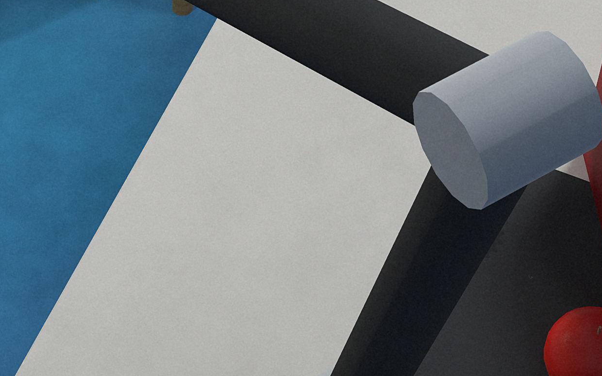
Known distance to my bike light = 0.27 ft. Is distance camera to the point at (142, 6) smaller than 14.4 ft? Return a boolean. true
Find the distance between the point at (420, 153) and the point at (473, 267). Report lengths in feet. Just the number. 2
